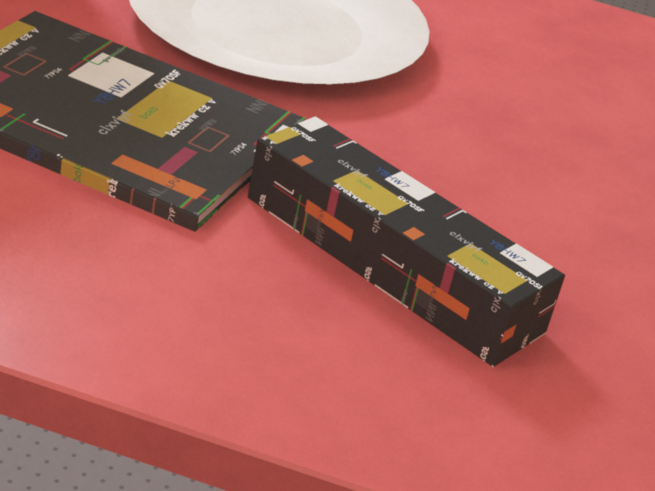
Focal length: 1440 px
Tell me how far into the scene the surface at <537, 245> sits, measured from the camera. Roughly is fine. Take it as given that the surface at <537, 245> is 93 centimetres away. 93 centimetres
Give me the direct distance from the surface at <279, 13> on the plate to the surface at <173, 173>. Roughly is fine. about 27 centimetres
